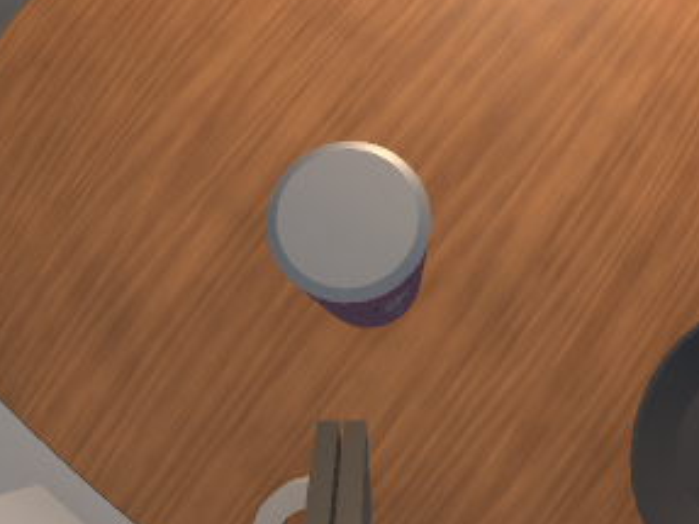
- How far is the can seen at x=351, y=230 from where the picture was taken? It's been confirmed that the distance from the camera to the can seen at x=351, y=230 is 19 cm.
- 19 cm
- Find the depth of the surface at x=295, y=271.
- 19 cm
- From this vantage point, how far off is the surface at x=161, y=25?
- 34 cm
